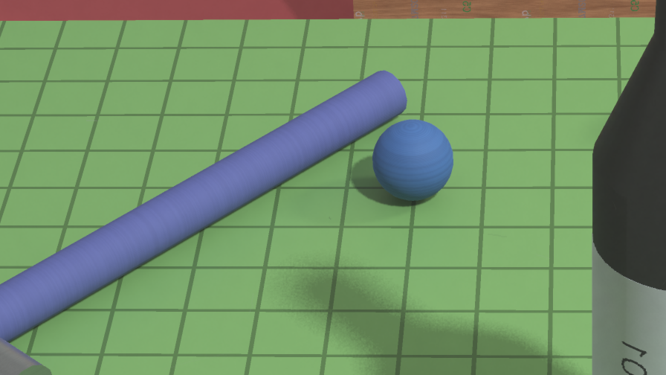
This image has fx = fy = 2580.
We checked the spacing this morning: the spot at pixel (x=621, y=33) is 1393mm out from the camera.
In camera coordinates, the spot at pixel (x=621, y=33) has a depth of 1393mm.
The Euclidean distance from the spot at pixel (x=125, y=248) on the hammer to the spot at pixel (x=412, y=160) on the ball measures 145mm.
